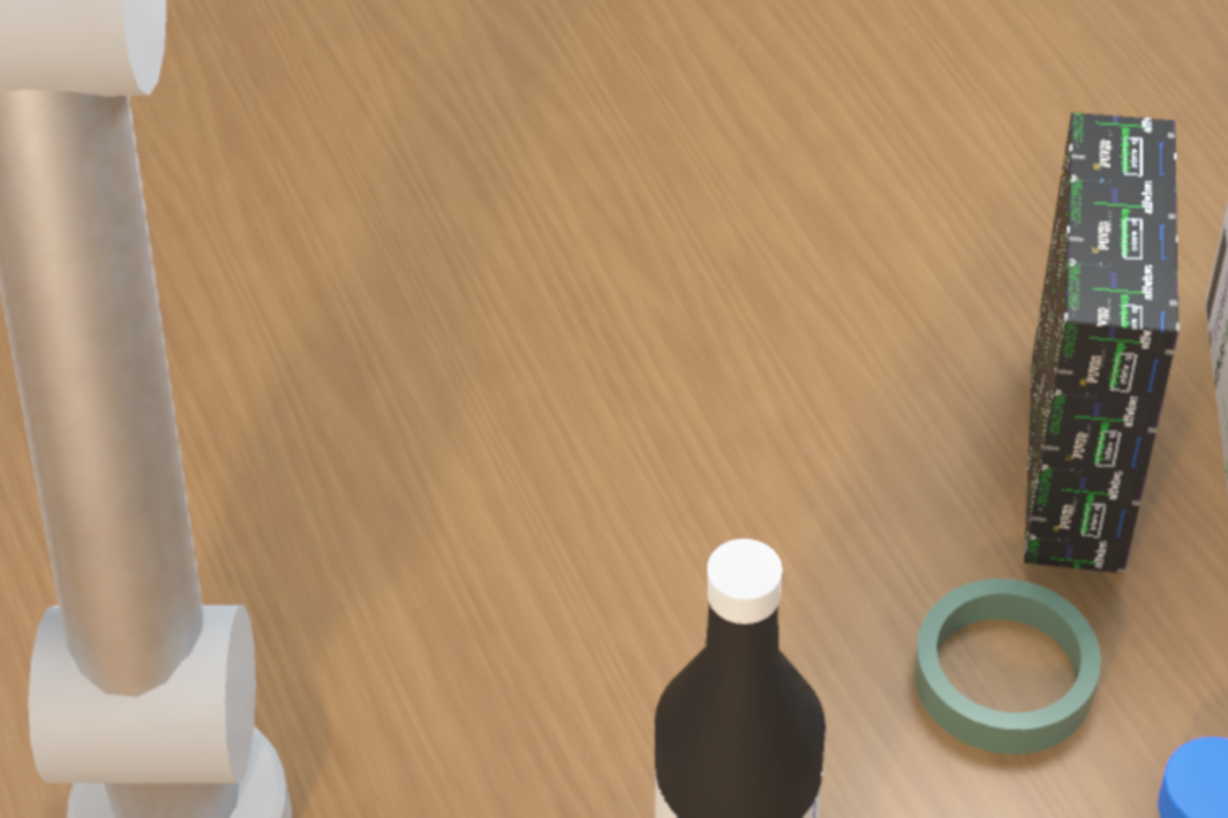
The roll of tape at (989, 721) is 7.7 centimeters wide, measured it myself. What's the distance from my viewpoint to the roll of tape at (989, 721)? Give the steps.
Real size ≈ 7.7 cm (as stated)
Edge pixels: (917, 651), (1096, 681)
Size in pixels = √((1096 - 917)² + (681 - 651)²) = 181 px
Focal length ≈ 2430 px
Depth = focal length × real size / size in pixels = 2430 × 7.7 / 181 = 103.4 cm
